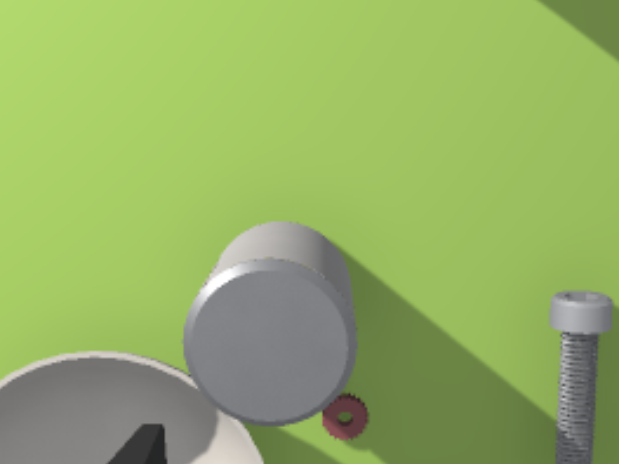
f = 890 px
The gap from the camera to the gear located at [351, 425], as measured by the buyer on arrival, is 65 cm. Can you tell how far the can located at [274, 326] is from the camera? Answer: 49.7 cm from the camera.
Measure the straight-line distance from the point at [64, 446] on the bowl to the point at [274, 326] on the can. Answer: Straight line: 25.7 cm.
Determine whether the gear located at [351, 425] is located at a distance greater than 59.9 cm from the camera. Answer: Yes.
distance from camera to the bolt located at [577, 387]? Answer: Depth: 62 cm.
